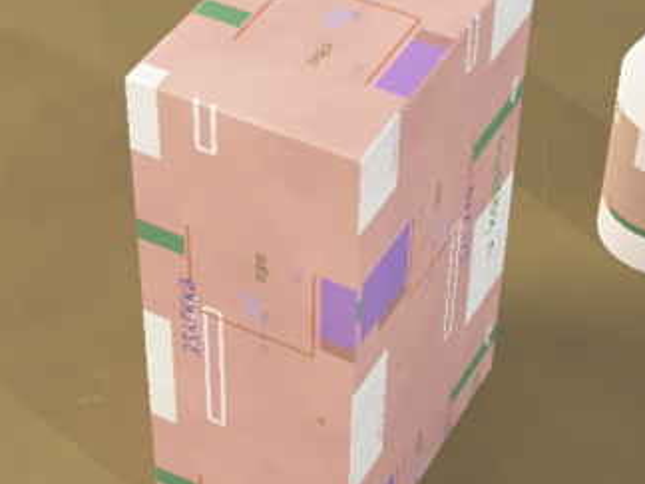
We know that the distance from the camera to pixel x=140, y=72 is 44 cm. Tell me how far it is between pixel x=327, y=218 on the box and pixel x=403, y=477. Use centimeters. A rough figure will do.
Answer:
13
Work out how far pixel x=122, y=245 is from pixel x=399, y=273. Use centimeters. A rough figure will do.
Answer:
19
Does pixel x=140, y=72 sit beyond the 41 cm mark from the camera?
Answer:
Yes
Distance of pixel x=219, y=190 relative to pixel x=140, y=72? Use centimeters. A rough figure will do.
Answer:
3
